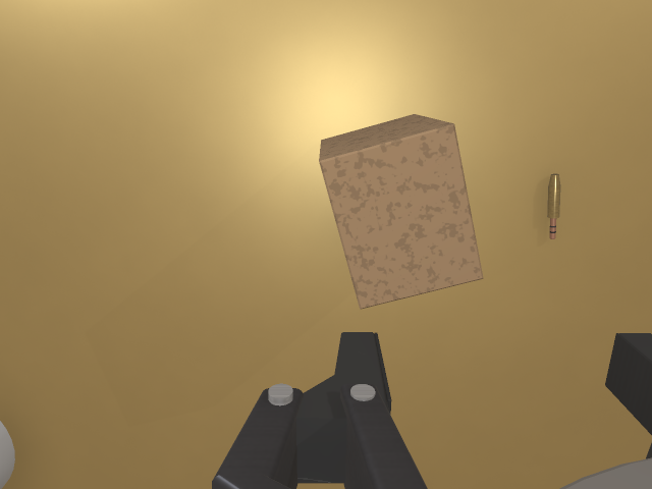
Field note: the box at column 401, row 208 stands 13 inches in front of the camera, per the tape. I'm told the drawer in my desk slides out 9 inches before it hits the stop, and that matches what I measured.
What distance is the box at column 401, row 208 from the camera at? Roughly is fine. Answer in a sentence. Along the camera's viewing axis, the box at column 401, row 208 is 13 inches out.
